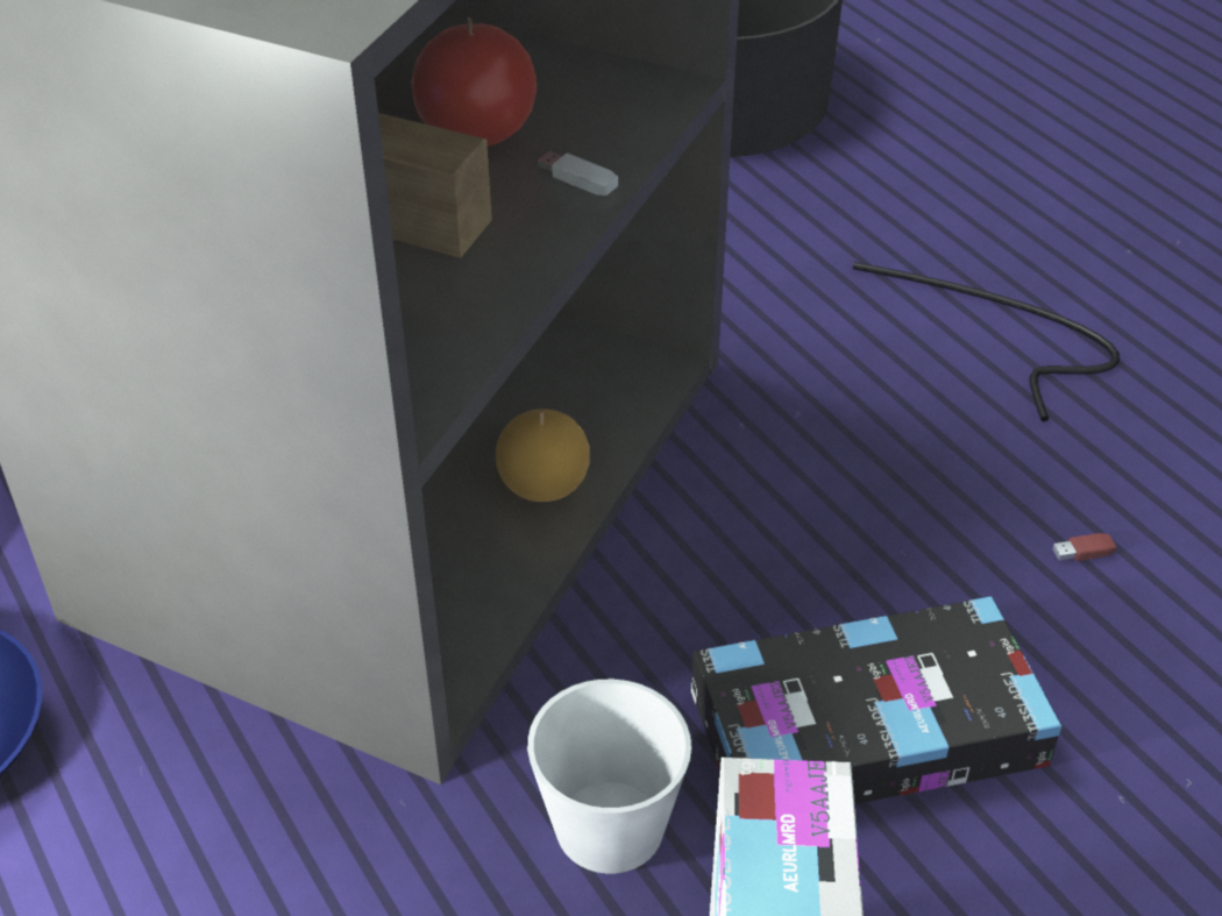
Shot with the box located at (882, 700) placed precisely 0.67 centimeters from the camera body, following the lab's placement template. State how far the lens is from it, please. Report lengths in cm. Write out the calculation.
0.67 centimeters can't be right, so I'll go by the picture.
True size: about 10.7 cm
Edges: (860, 620), (892, 797)
Size in the image = sqrt((892 - 860)^2 + (797 - 620)^2) = 180 px
Focal length: about 1680 px
Distance from the camera = focal length * true size / size in the image = 1680 * 10.7 / 180 = 99.9 cm
